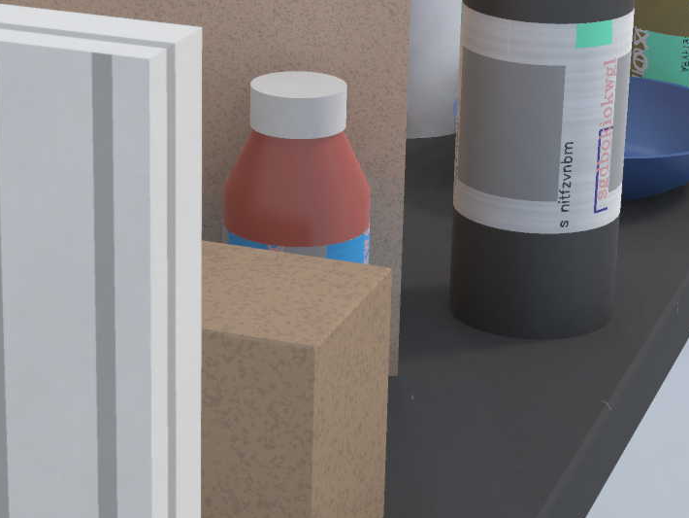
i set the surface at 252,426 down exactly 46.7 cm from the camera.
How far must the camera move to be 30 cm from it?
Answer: 16.7 cm
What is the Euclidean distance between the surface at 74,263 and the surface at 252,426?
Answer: 20.2 cm
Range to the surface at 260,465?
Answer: 46.9 cm
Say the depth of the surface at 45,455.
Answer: 27.9 cm
